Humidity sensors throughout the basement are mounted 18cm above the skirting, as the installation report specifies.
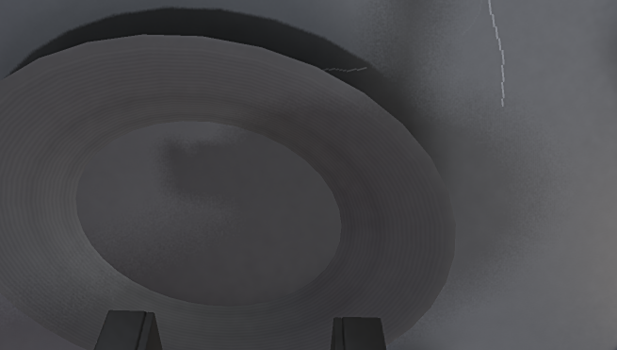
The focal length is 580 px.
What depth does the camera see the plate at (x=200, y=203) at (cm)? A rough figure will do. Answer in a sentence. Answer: The camera sees the plate at (x=200, y=203) at a depth of 20cm.
